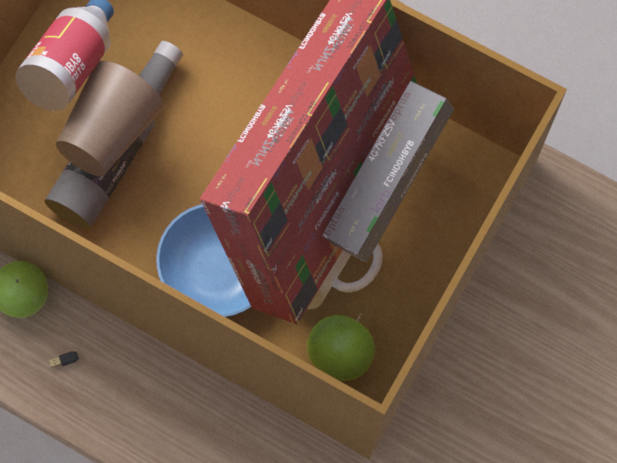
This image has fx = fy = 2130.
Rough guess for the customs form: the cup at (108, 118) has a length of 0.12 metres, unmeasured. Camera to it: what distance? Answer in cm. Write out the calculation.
Real span: about 12.1 cm
Opposite edges: (74, 164), (137, 75)
Span in the image = sqrt((137 - 74)^2 + (164 - 75)^2) = 109 px
Depth = focal length * real span / span in the image = 2130 * 12.1 / 109 = 236.4 cm
